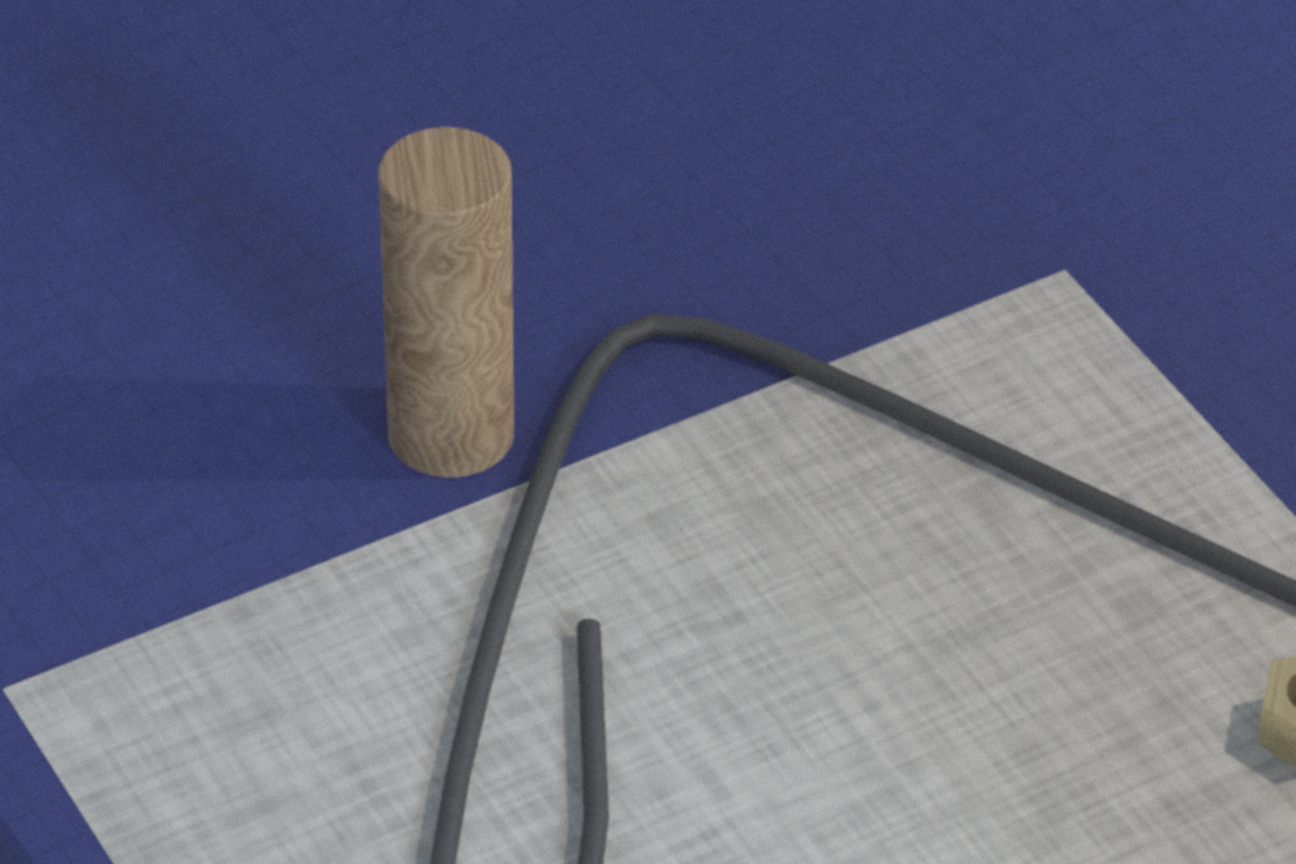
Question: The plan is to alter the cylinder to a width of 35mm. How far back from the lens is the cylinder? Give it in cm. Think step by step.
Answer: Real span ≈ 3.1 cm
Edge pixels: (384, 303), (512, 301)
Span in the image = sqrt((512 - 384)^2 + (303 - 301)^2) = 128 px
Focal length ≈ 4620 px
Depth = focal length * real span / span in the image = 4620 * 3.1 / 128 = 111.9 cm
